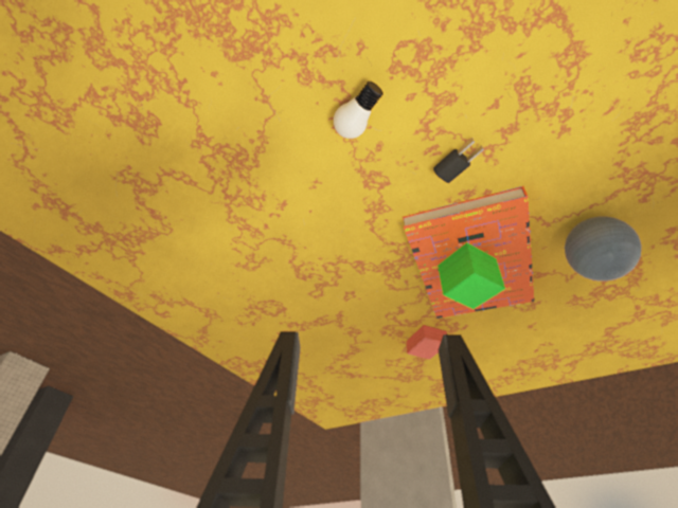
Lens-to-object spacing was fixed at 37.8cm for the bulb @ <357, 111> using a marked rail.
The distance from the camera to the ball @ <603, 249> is 44.9cm.
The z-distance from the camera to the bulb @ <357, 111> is 37.8cm.
